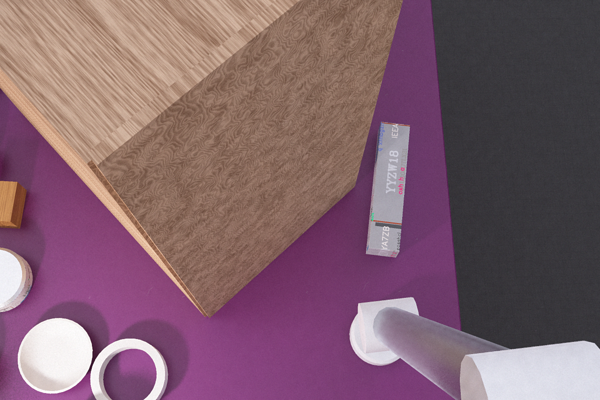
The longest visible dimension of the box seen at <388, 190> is 19 cm.
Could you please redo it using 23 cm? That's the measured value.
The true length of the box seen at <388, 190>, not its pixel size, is 23 cm.
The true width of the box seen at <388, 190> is 5 cm.
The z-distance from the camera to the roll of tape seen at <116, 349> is 116 cm.
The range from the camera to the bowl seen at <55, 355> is 118 cm.
